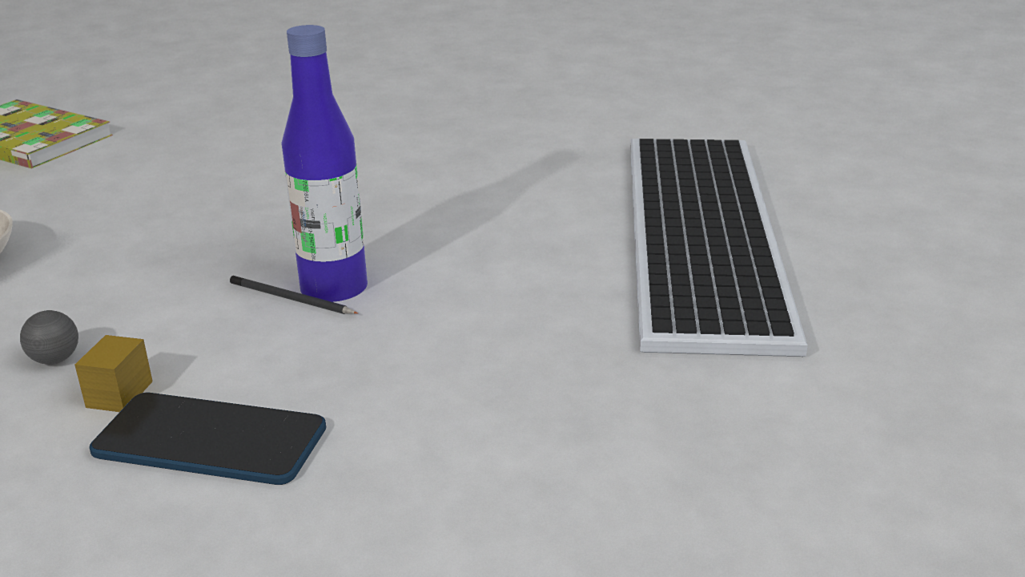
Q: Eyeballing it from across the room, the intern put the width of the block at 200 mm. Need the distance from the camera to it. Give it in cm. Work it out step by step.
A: Physical size ≈ 5.1 cm
Edges: (79, 380), (148, 365)
Size in the image = √((148 − 79)² + (380 − 365)²) = 71 px
Focal length ≈ 1080 px
Distance = focal length × physical size / size in the image = 1080 × 5.1 / 71 = 77.6 cm
